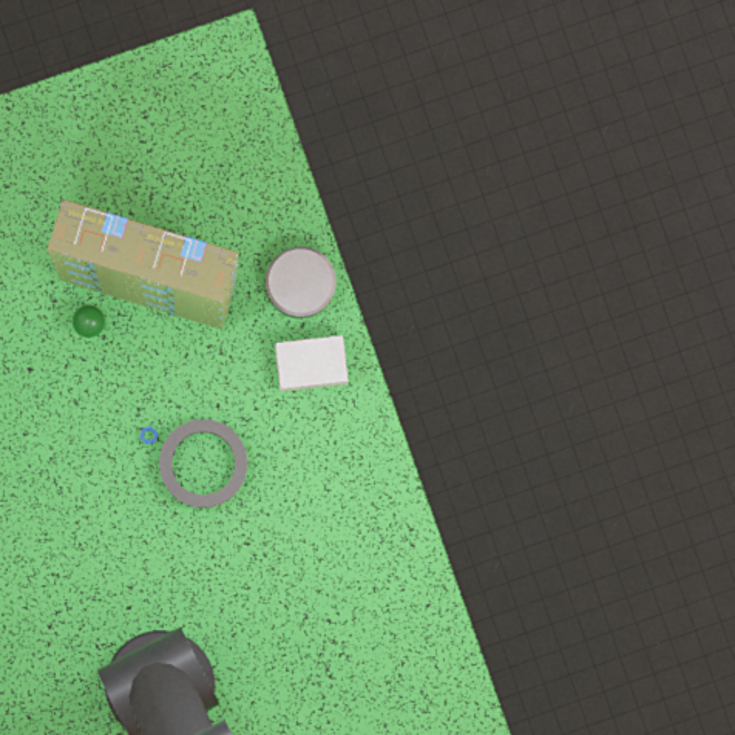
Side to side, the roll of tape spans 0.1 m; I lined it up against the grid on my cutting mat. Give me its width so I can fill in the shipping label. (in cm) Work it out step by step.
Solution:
Physical size = 10.0 cm (from the question)
No estimate is needed, so the answer is 10.0 cm.
